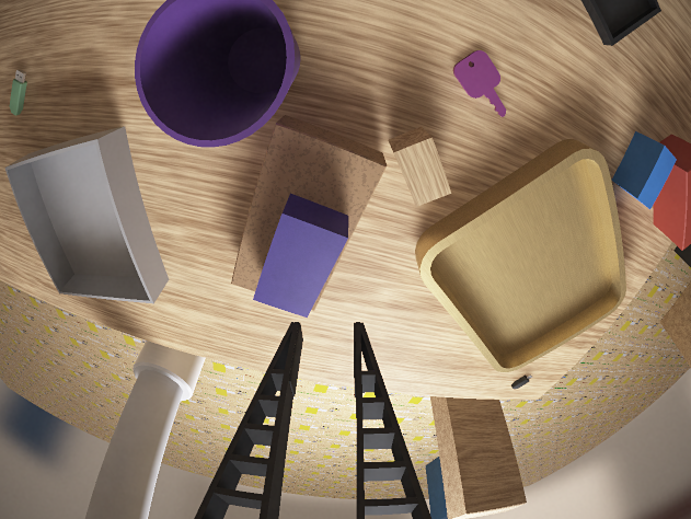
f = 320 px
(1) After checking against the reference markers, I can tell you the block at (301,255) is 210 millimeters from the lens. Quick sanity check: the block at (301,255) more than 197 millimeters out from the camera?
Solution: Yes.
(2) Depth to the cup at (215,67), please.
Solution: 172 millimeters from the camera.
